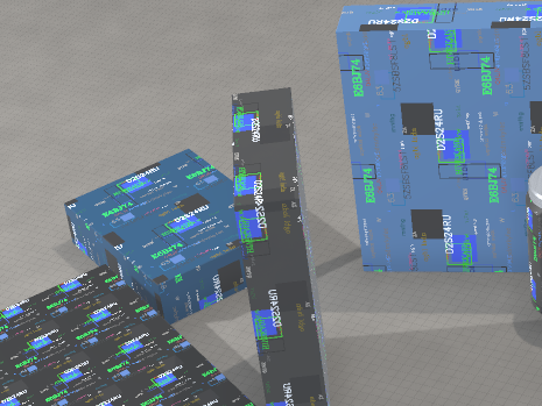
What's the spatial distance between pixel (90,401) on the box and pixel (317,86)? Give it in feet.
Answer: 2.2
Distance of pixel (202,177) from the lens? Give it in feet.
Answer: 6.5
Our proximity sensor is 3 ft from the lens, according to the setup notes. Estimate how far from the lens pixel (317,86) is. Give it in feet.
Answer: 7.3
